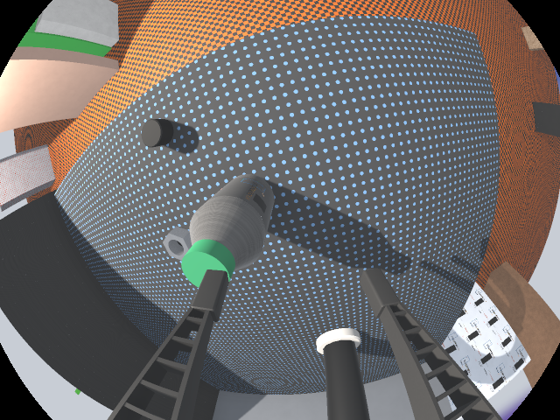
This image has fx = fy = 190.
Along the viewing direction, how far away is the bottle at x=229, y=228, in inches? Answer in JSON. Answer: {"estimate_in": 4.5}
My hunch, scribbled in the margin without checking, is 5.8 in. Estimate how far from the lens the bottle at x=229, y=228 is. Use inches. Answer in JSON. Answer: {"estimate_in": 4.5}
